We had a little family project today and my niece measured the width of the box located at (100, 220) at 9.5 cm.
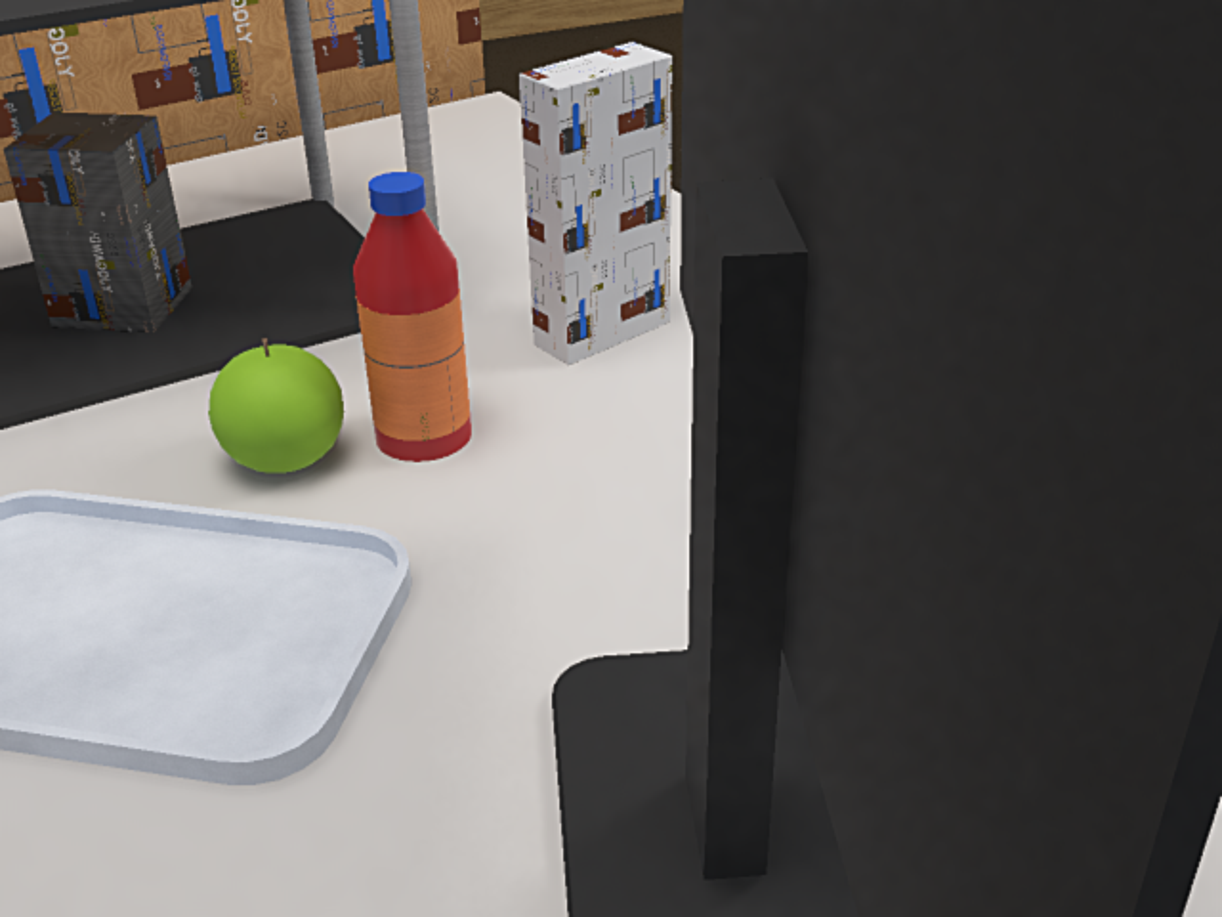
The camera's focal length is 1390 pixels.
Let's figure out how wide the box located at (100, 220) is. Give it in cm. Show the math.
Real size ≈ 9.5 cm (given)
There's nothing to calculate: the width is 9.5 cm.
